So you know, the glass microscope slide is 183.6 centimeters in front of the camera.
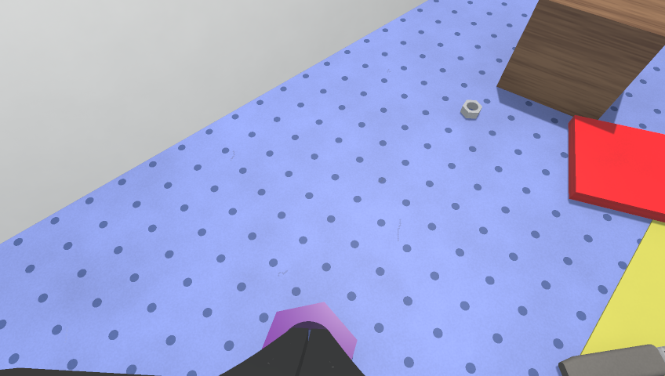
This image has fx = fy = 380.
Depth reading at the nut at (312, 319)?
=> ~14.2 centimeters
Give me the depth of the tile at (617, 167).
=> ~18.9 centimeters
